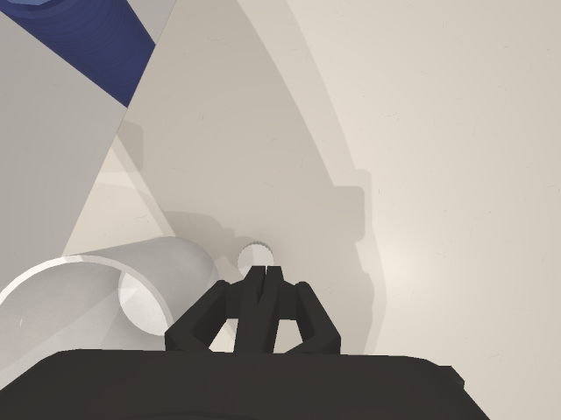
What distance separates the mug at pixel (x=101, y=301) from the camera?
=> 164 millimetres
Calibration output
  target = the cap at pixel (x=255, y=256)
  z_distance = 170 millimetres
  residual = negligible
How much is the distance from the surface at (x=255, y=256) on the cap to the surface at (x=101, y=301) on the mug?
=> 113 millimetres
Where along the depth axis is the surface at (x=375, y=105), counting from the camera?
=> 198 millimetres
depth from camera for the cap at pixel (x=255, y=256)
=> 170 millimetres
